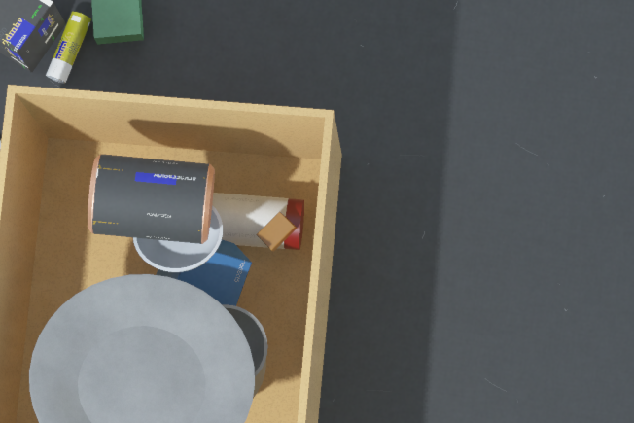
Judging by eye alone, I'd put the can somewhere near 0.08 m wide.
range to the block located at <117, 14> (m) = 2.71
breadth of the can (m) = 0.07
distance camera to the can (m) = 2.47
